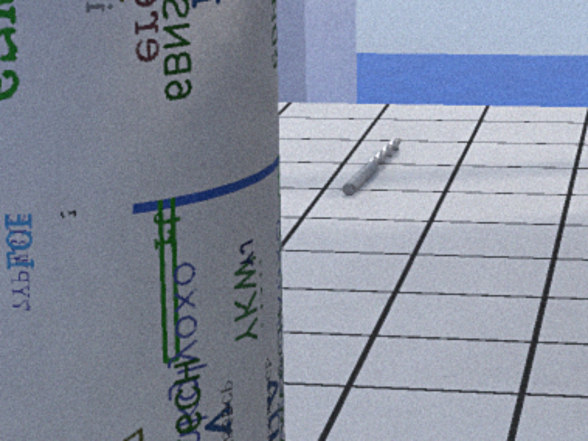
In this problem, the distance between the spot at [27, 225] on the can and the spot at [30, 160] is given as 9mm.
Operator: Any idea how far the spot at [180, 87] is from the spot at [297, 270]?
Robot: The distance from the spot at [180, 87] to the spot at [297, 270] is 220mm.
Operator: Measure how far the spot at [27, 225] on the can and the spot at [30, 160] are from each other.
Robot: The spot at [27, 225] on the can and the spot at [30, 160] are 9mm apart.
